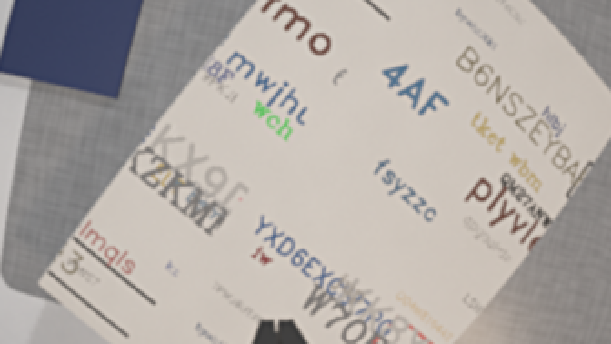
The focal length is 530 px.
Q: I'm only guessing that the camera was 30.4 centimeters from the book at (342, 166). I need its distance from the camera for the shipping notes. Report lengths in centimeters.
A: 22.2
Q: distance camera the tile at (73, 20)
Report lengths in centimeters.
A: 23.5
